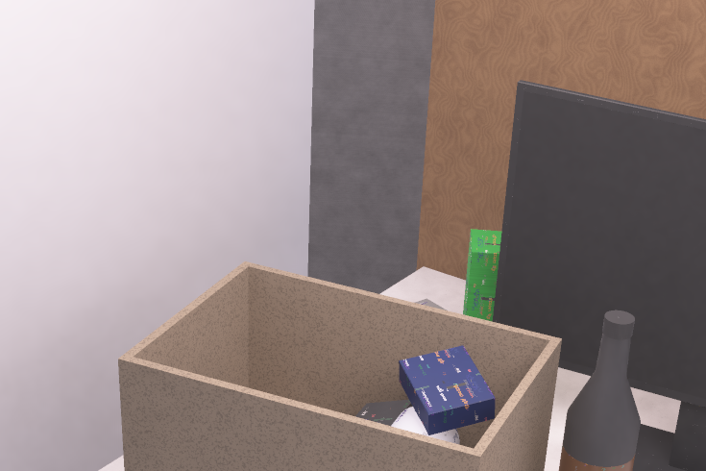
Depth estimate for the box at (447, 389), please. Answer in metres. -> Roughly 1.4 meters
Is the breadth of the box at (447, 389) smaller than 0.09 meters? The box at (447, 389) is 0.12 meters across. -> No
